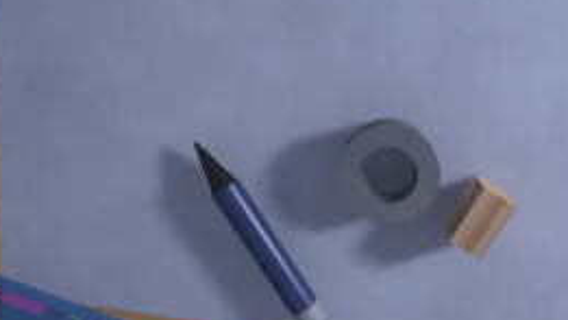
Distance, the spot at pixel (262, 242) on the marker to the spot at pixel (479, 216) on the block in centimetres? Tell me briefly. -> Somewhere around 12.3 cm.
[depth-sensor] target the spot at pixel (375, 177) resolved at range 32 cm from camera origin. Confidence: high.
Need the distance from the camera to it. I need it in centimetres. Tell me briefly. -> That's given as 32 cm.
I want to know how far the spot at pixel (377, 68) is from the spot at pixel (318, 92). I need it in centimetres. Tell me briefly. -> I get 3.8 cm.
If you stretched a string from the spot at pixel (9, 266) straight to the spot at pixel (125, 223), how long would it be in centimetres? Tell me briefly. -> I get 8.5 cm.
